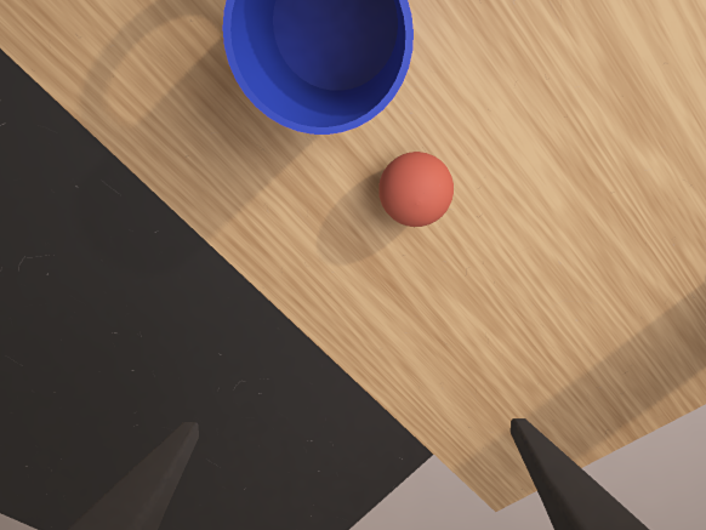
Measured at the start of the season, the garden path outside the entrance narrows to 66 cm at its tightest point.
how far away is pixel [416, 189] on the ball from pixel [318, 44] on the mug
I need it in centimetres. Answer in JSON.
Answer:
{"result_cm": 9.5}
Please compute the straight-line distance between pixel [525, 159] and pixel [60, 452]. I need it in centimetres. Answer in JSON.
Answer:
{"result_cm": 42.4}
